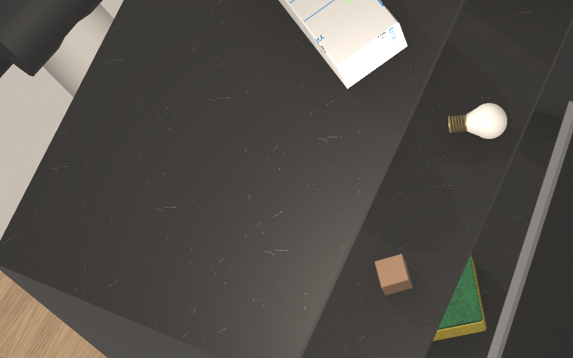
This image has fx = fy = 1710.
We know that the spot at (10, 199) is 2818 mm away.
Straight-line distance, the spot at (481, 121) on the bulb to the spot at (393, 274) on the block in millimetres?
139 mm
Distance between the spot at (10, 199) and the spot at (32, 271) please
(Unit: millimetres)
1755 mm
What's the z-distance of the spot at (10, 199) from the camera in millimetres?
2818 mm
